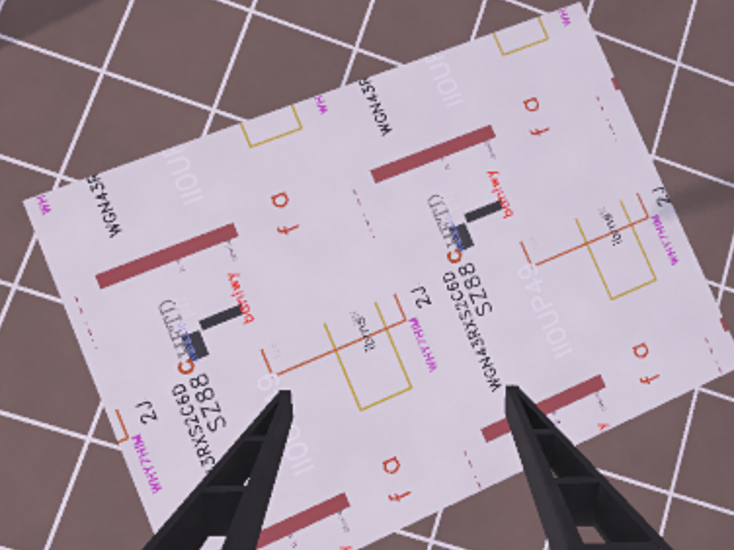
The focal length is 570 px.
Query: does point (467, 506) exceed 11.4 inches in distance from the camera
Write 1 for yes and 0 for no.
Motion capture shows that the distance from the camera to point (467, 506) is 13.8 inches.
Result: 1
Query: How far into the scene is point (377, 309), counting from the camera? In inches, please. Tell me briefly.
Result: The camera is 14.3 inches from point (377, 309).
